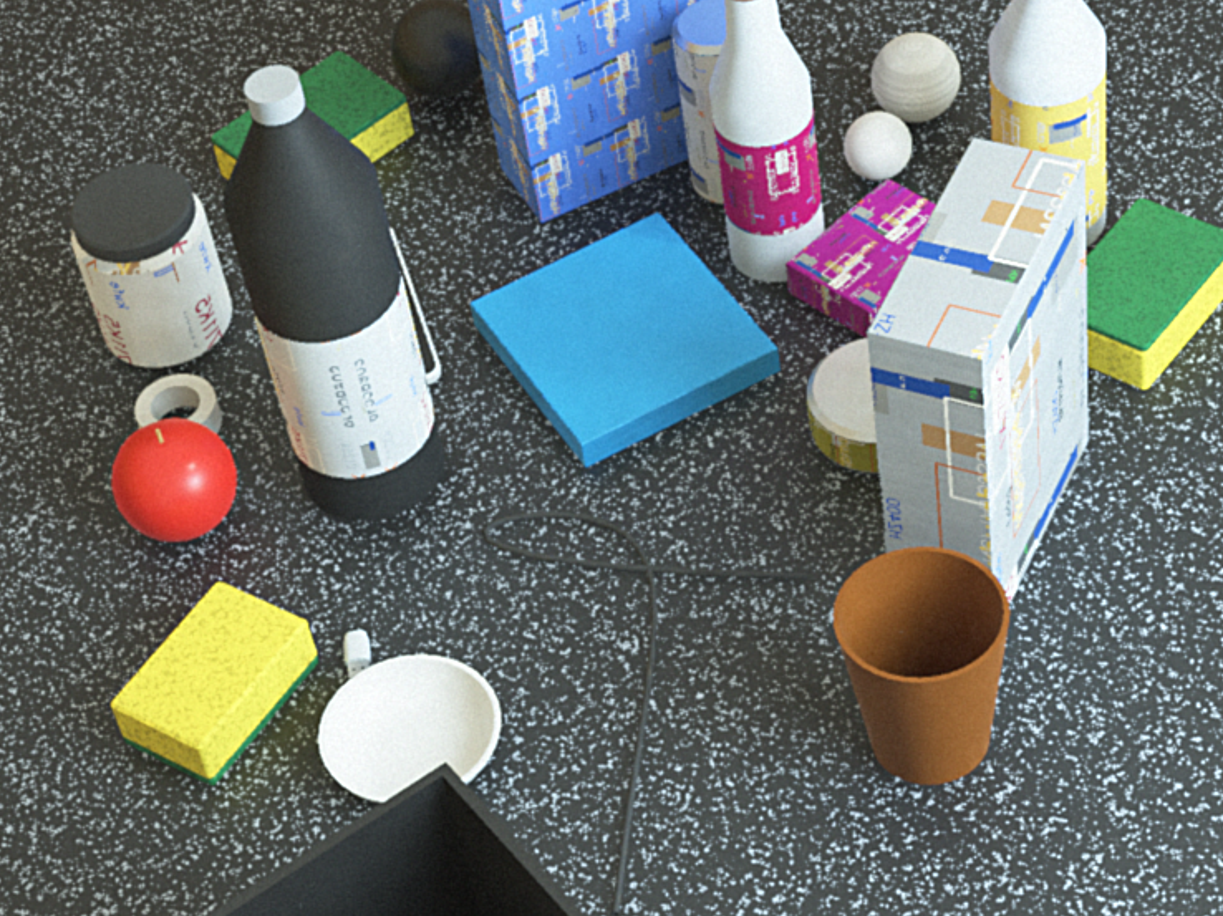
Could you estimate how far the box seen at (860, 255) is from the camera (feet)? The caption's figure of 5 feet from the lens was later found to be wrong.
6 feet, roughly.
